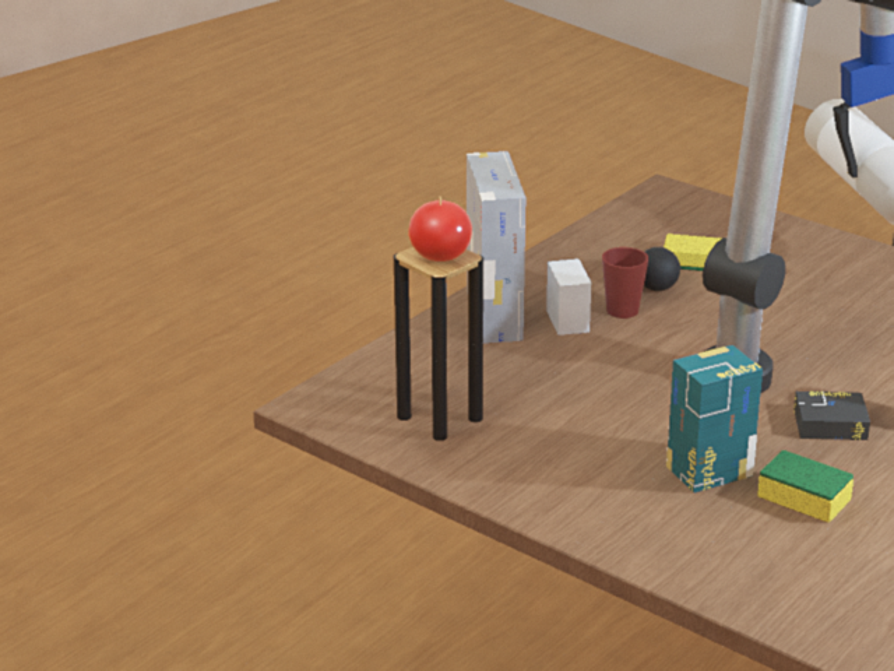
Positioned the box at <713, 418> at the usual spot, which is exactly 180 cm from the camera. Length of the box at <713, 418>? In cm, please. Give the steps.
Depth = 180.0 cm, as given
Edge pixels: (709, 488), (718, 348)
Apparent span = sqrt((718 - 709)**2 + (488 - 348)**2) = 140 px
Focal length ~ 1810 px
Physical span = depth * apparent span / focal length = 180.0 * 140 / 1810 = 13.9 cm
